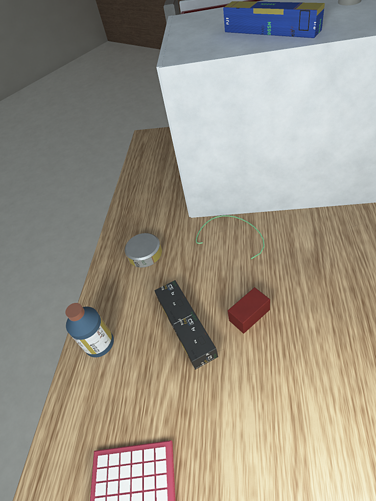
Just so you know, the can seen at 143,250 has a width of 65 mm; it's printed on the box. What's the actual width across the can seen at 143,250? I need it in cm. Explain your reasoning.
True span = 6.5 cm (your figure)
Answer: 6.5 cm
